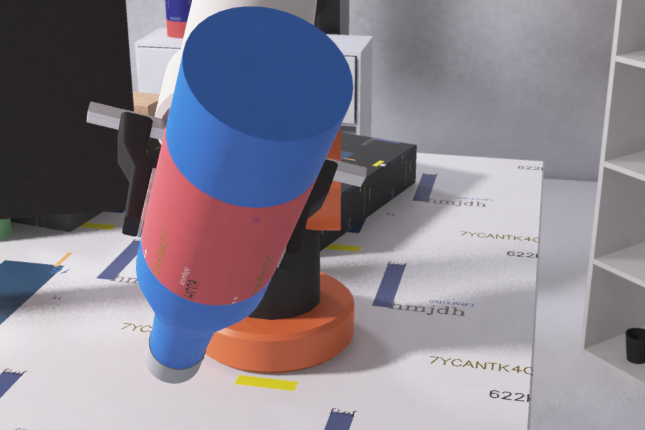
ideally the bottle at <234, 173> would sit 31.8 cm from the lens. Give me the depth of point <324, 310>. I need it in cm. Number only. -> 82.3
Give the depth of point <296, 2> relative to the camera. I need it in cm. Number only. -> 49.4
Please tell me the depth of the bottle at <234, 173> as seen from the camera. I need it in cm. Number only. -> 34.3
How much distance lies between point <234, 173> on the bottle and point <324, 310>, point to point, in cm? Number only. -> 49
